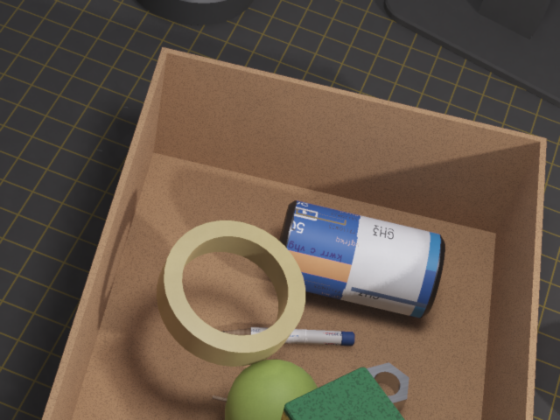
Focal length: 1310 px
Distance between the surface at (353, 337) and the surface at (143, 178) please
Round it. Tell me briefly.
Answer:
Roughly 21 centimeters.
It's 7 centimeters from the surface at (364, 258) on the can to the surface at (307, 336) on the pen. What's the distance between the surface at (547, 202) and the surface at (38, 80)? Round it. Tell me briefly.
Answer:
I get 43 centimeters.
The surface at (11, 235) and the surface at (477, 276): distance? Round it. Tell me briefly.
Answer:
I get 36 centimeters.
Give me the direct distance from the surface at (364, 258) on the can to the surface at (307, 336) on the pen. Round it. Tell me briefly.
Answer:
Straight line: 7 centimeters.
